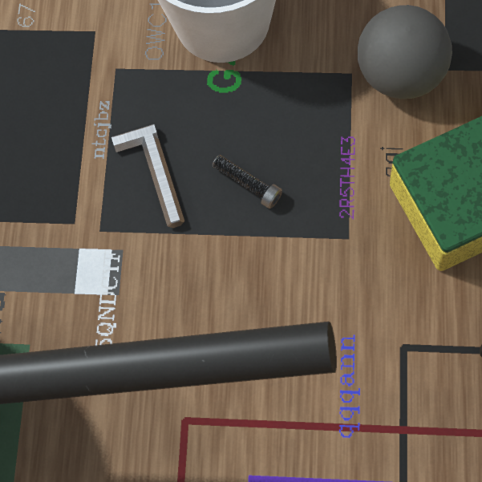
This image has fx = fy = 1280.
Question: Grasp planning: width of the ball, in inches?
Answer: Around 1.9 inches, I'd say.

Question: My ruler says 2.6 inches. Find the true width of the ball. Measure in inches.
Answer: 2.6 inches

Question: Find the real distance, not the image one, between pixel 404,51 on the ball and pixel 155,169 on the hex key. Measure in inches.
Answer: I get 7.8 inches.

